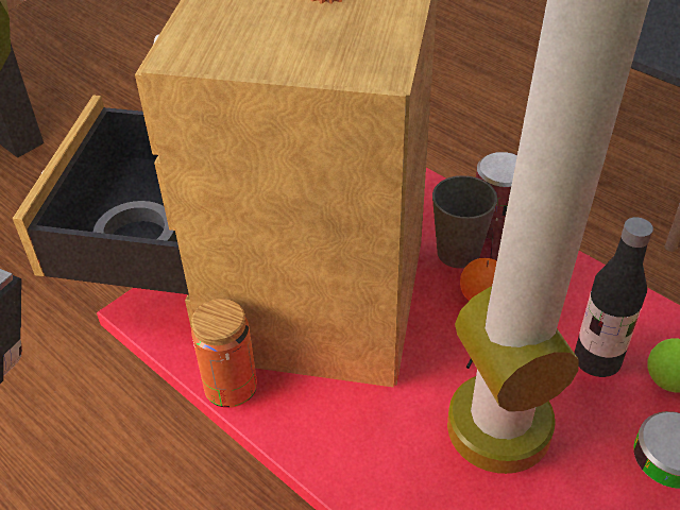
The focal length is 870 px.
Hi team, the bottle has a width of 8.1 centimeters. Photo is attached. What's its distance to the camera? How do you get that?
True size = 8.1 cm (your figure)
Edges: (592, 288), (642, 305)
Size in the image = √((642 − 592)² + (305 − 288)²) = 53 px
Distance = focal length × true size ÷ size in the image = 870 × 8.1 ÷ 53 = 133.0 cm
